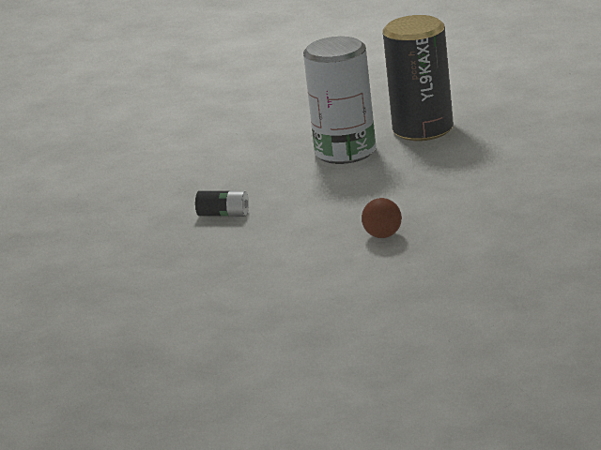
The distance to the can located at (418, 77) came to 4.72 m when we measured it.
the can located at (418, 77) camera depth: 4.72 m
